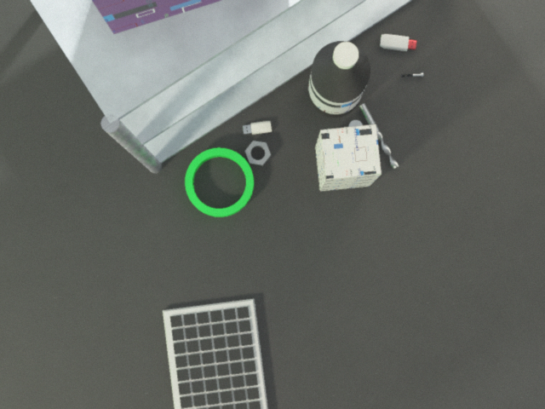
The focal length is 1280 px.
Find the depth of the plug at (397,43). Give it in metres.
1.83 meters.
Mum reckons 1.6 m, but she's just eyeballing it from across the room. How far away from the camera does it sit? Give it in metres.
1.83 meters.
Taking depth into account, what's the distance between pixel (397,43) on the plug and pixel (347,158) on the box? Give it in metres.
0.28 meters.
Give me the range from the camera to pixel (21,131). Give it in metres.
1.83 meters.
